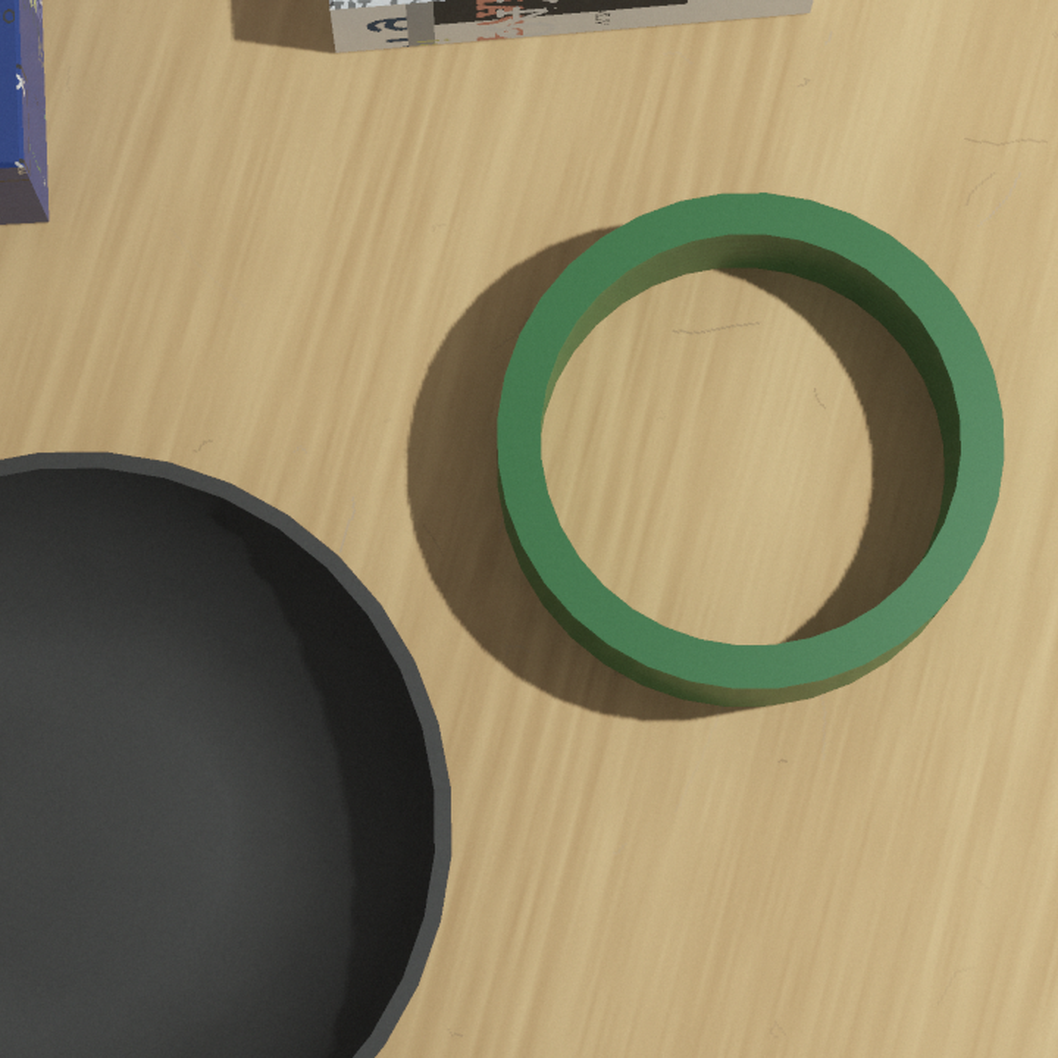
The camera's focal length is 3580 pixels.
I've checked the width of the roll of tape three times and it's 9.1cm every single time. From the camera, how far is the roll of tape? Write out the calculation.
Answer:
Physical size = 9.1 cm (as stated)
Opposite edges: (497, 449), (1004, 449)
Size in pixels = 1004 − 497 = 507 px
Depth = focal length × physical size / size in pixels = 3580 × 9.1 / 507 = 64.3 cm
